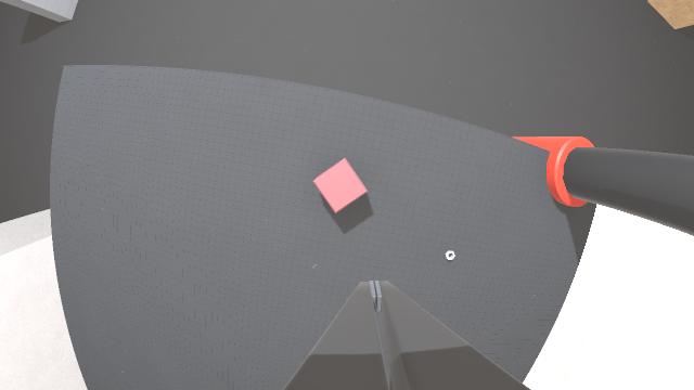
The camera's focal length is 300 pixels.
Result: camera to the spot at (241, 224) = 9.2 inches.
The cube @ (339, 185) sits 8 inches from the camera.
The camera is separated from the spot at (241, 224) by 9.2 inches.
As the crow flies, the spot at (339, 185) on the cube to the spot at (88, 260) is 11.4 inches.
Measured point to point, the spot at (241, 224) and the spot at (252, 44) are 24.7 inches apart.
